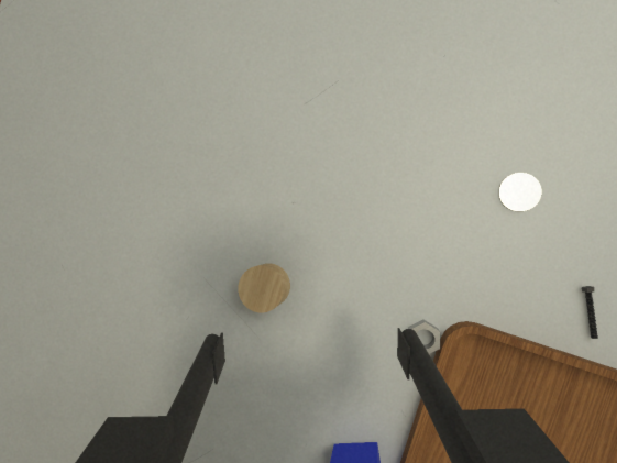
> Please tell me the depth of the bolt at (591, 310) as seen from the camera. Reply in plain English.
Roughly 25.9 centimeters.
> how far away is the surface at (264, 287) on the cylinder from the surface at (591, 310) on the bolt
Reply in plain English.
Approximately 20.7 centimeters.
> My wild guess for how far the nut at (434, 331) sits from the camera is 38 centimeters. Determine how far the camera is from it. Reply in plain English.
Roughly 26.9 centimeters.
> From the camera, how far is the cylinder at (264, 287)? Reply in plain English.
About 27.7 centimeters.
